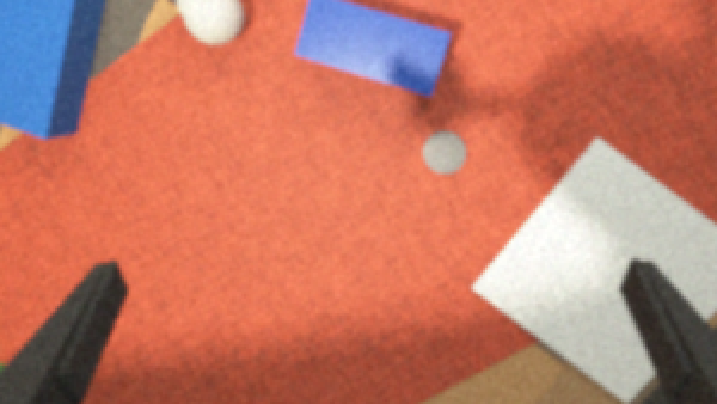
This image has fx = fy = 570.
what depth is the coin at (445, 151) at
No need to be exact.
~30 centimetres

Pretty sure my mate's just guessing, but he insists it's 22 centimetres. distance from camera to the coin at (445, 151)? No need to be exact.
~30 centimetres

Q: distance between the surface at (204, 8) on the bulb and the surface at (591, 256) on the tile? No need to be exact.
~24 centimetres

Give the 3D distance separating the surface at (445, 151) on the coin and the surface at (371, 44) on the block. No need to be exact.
~7 centimetres

